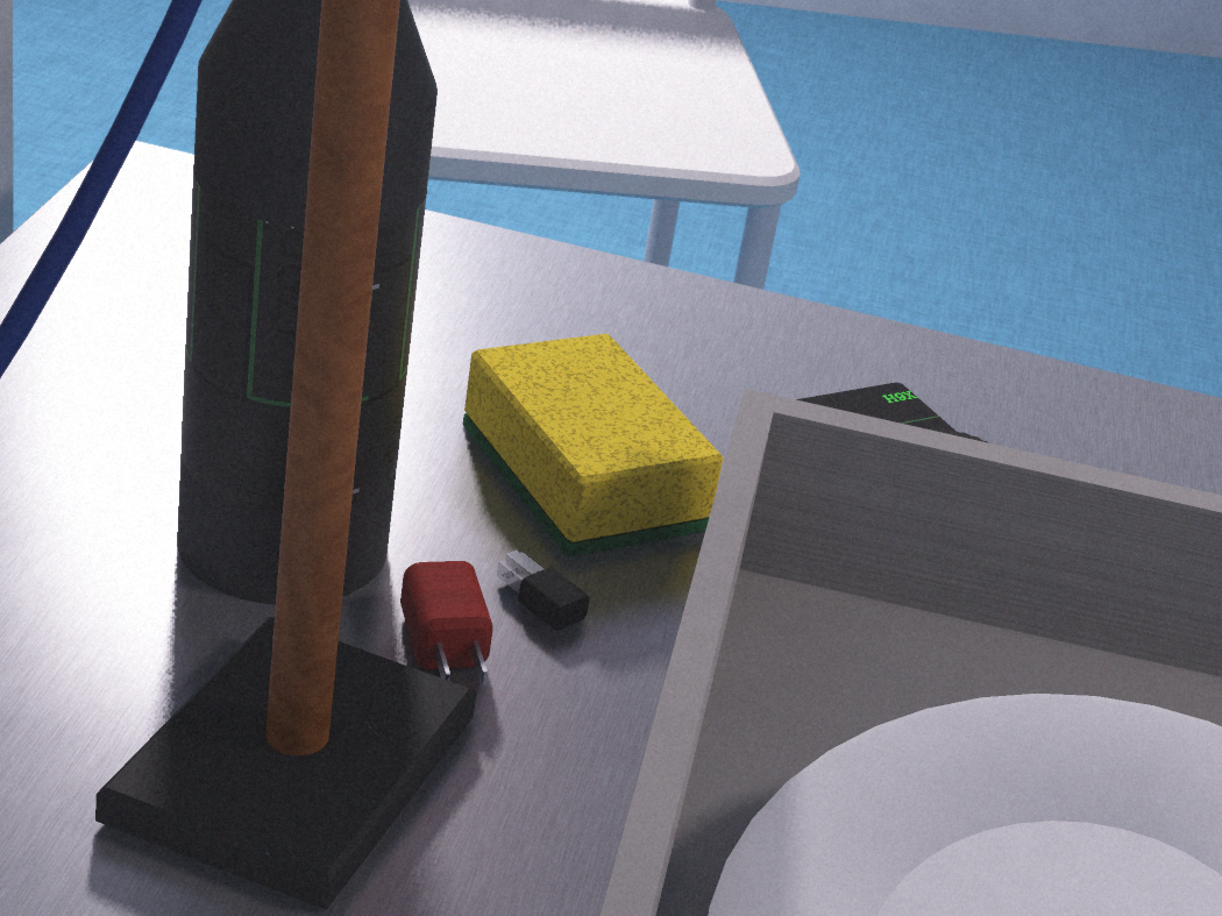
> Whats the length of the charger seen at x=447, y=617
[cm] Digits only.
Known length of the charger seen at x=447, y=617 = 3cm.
3
